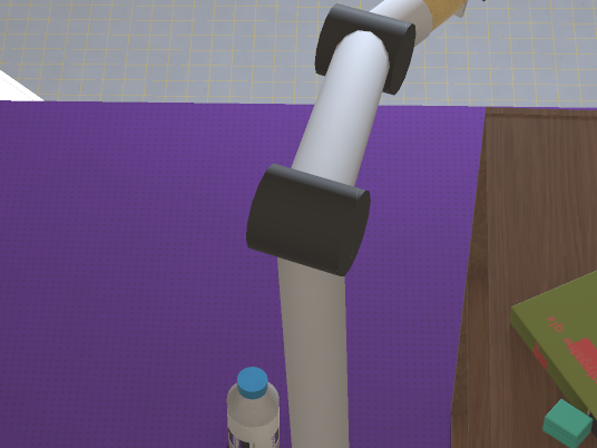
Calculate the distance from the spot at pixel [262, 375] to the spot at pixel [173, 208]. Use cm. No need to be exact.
35
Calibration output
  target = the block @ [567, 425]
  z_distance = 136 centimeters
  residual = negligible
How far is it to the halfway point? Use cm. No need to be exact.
68
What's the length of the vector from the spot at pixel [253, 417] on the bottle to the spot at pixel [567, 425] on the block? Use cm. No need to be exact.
52
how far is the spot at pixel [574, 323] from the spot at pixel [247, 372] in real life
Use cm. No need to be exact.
48
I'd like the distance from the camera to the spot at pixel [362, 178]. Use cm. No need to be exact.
212
